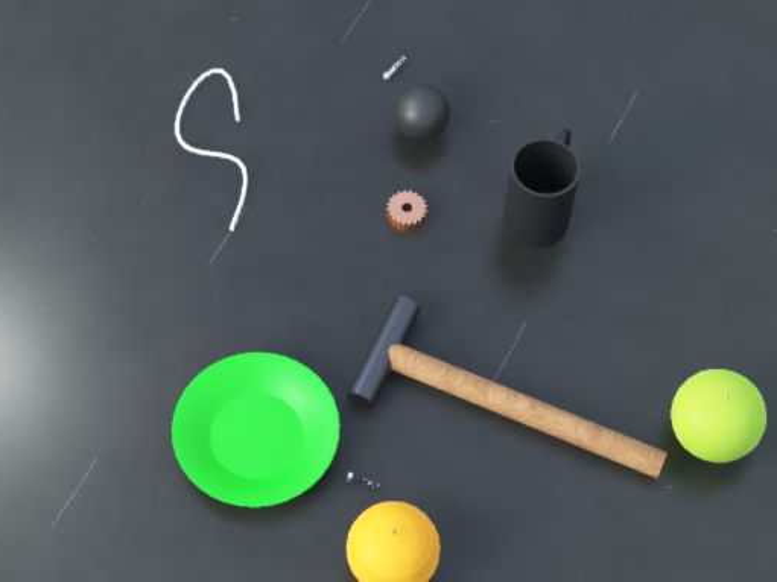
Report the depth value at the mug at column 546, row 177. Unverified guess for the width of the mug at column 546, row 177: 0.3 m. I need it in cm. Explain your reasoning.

True span: about 6.4 cm
Edge pixels: (507, 182), (575, 192)
Span in the image = sqrt((575 - 507)^2 + (192 - 182)^2) = 69 px
Focal length: about 1730 px
Depth = focal length * true span / span in the image = 1730 * 6.4 / 69 = 160.5 cm
